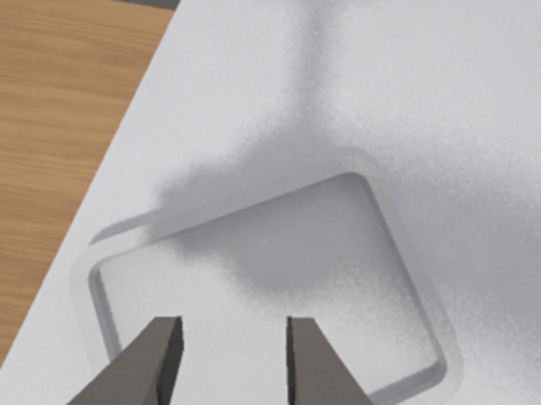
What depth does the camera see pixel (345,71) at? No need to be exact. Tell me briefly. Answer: Estimated at 0.24 m.
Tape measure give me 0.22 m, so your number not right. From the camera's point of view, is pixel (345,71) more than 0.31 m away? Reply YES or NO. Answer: NO.
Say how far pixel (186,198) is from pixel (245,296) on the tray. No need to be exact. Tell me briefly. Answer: 0.05 m
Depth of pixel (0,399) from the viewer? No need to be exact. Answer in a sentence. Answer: The depth is 0.18 m.
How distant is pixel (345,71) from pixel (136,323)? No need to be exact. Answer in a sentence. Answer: I get 0.15 m.
